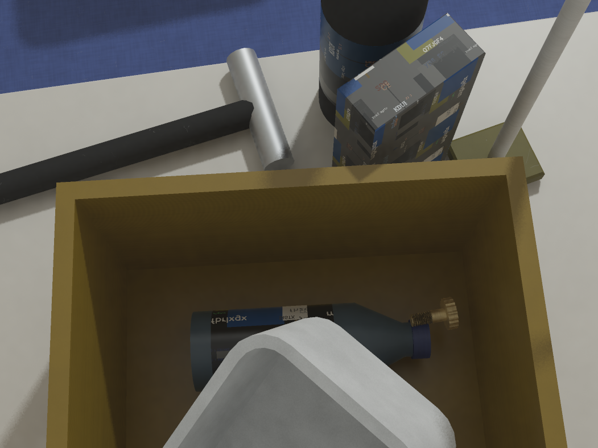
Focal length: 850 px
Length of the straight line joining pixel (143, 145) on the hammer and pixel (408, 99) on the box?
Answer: 26.6 cm.
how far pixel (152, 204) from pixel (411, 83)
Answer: 18.5 cm.
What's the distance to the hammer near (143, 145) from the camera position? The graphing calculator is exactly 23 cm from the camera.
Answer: 71.1 cm.
